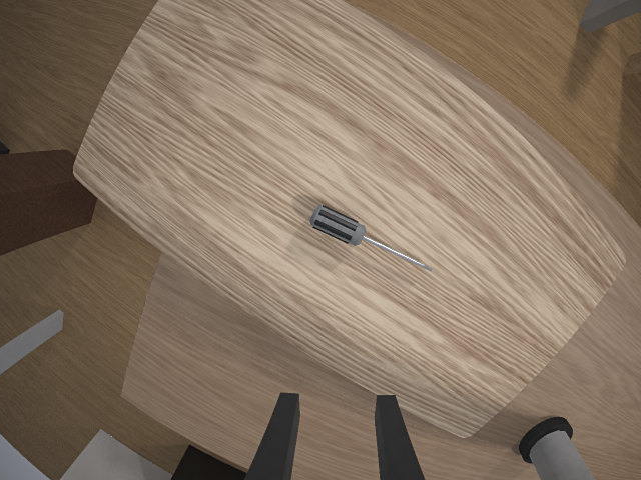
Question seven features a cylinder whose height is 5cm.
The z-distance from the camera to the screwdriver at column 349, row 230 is 30.7cm.
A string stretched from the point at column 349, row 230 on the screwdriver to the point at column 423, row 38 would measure 111.9cm.
